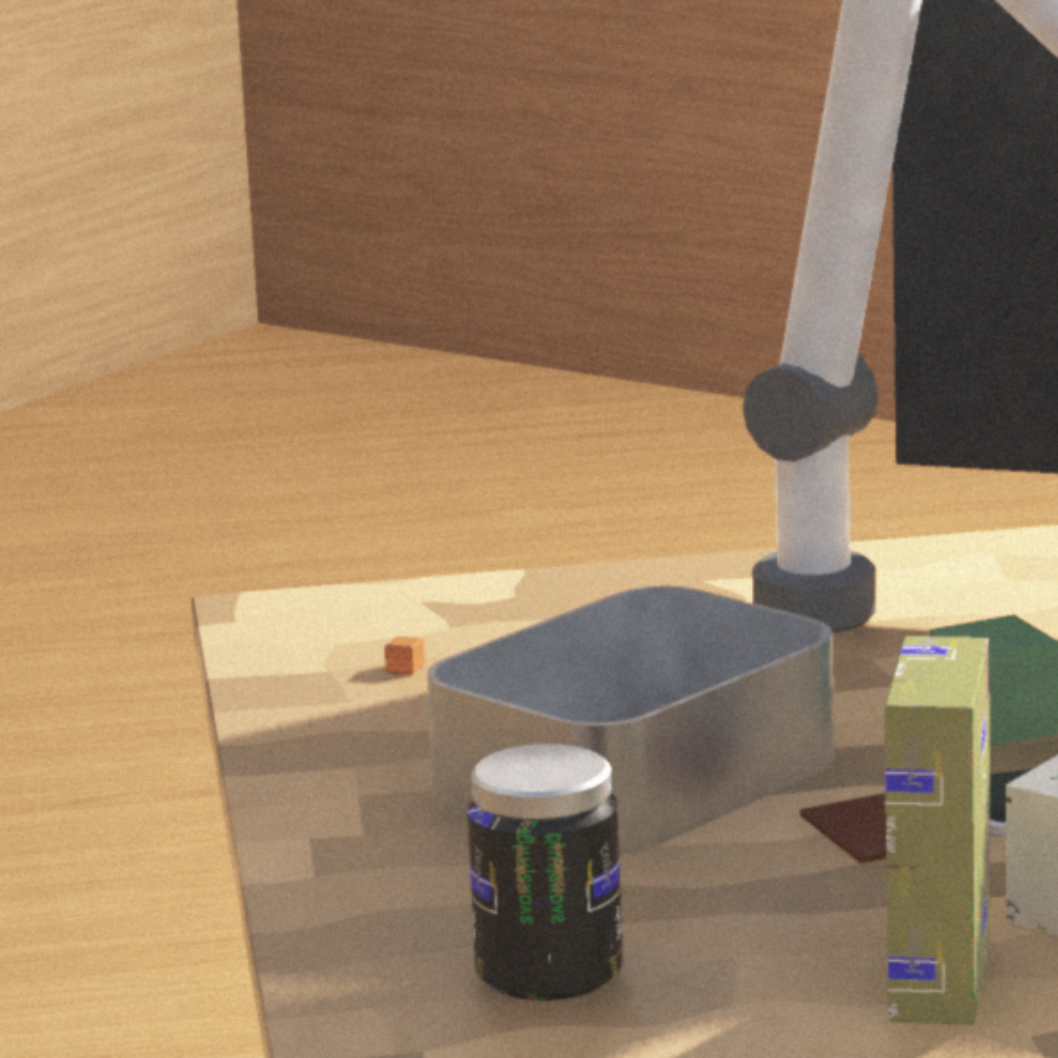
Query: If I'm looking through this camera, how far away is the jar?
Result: Around 6 ft
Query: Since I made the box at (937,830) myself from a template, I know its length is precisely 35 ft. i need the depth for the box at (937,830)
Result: Around 5.9 ft
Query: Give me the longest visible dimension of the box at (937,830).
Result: It looks closer to 0.6 ft, so I'd double-check that 35 ft.
